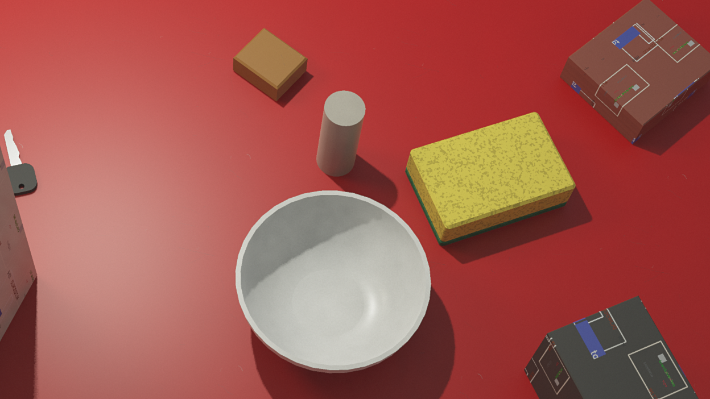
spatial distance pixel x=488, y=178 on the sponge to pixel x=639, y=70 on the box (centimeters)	14.8
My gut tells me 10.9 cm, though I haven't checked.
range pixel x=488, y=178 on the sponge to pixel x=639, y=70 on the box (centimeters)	14.8
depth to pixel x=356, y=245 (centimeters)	85.5
